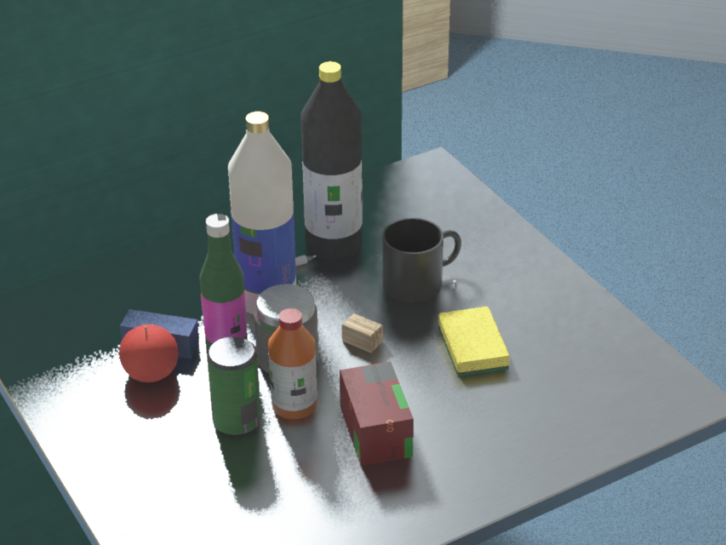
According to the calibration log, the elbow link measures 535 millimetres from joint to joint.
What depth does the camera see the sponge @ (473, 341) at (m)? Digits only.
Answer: 2.21
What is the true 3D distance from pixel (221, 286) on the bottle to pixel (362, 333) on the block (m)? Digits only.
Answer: 0.22
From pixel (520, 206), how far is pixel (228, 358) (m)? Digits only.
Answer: 2.11
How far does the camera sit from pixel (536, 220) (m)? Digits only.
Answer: 4
